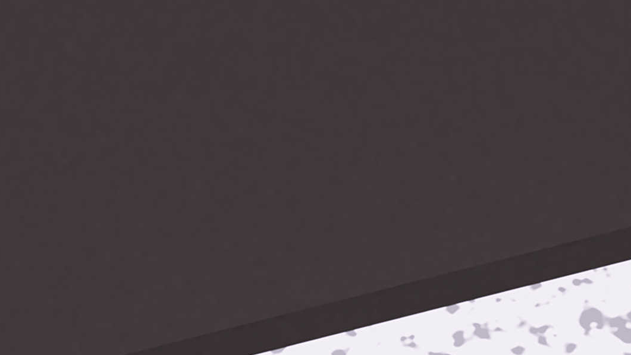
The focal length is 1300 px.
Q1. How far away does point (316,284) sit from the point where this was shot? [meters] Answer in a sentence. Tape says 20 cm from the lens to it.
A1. No need to estimate: it's 0.2 meters.

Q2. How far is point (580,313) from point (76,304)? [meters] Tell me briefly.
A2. 0.149 meters

